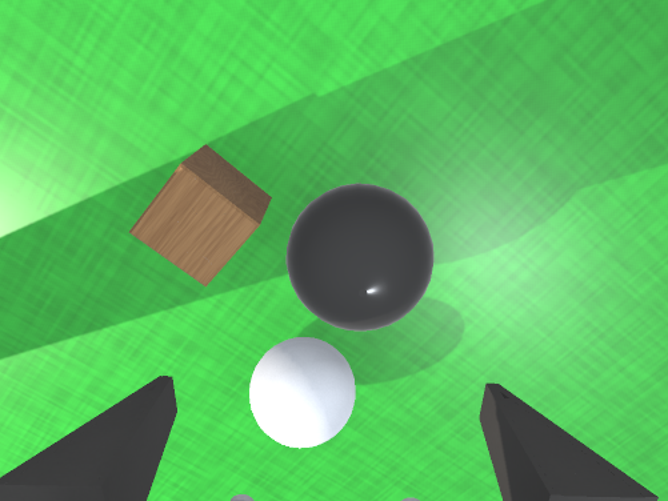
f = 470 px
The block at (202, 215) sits 0.199 m from the camera.
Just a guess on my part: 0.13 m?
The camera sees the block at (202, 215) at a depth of 0.199 m.
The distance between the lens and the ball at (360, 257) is 0.18 m.
